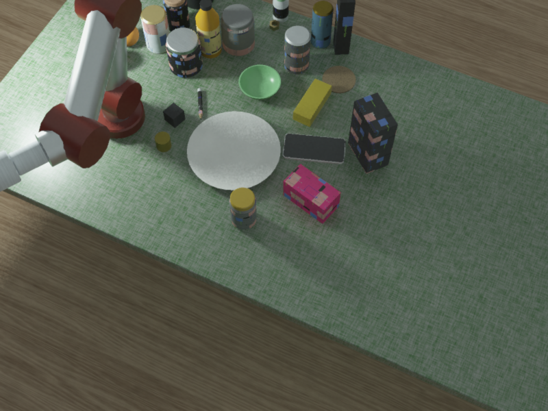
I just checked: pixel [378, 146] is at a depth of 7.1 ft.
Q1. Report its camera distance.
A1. 7.1 ft

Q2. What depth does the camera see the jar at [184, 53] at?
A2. 7.7 ft

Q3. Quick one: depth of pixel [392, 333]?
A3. 6.7 ft

